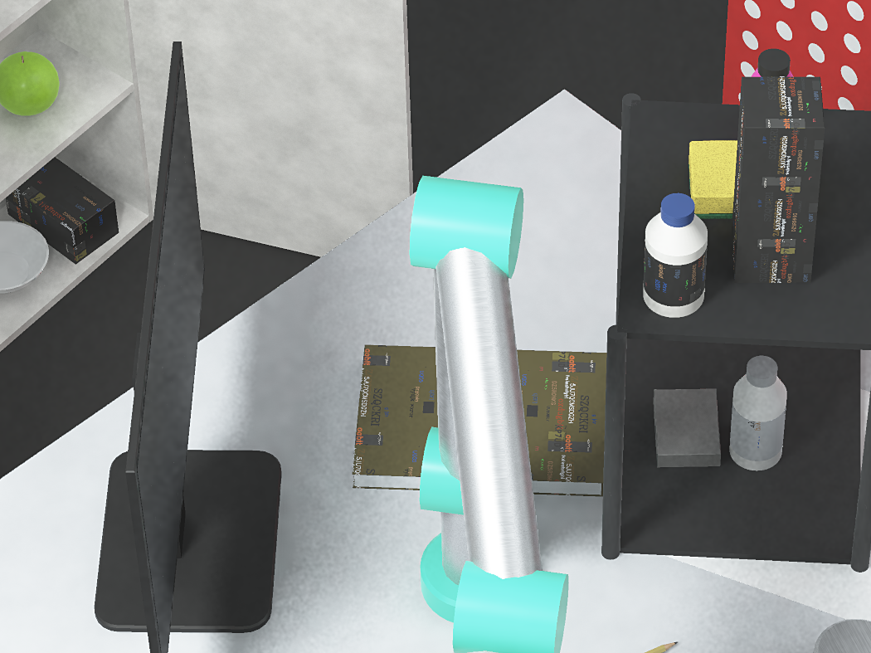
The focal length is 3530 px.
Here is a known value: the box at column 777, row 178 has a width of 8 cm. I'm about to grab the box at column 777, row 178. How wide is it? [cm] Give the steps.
Actual span = 8.0 cm (your figure)
Answer: 8.0 cm
